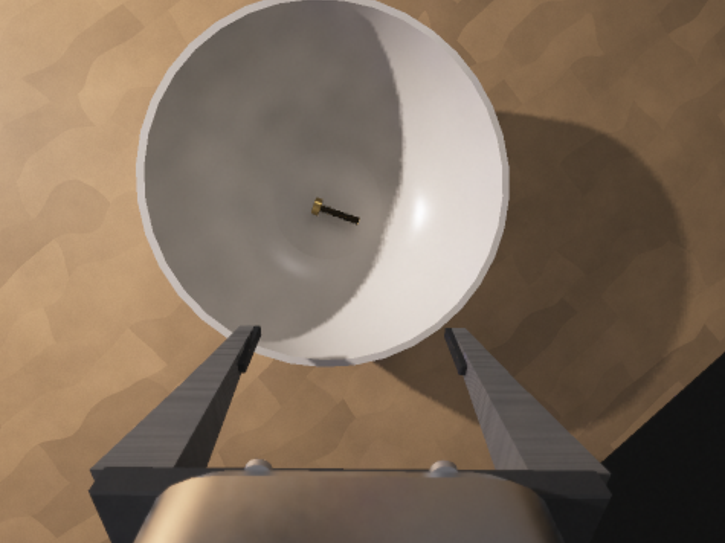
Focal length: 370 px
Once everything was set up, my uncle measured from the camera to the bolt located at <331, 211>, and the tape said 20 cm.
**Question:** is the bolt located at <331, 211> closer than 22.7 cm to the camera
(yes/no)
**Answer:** Yes

